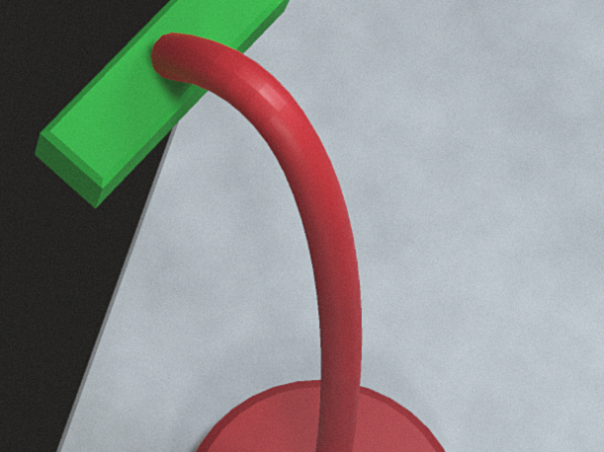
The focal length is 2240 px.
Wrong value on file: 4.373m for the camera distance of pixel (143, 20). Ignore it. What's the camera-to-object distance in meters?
Approx. 2.026m.
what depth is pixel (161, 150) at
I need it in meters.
Approx. 1.977m.
